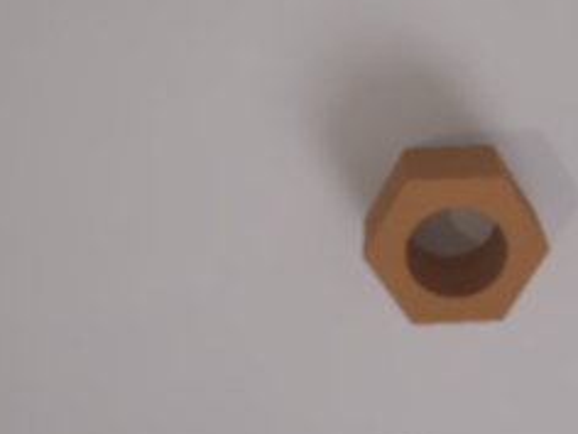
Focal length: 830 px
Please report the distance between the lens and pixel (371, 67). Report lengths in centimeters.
19.6 centimetres, roughly.
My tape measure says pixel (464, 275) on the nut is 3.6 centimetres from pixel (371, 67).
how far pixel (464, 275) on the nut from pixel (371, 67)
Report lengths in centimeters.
From what you told me, 3.6 centimetres.
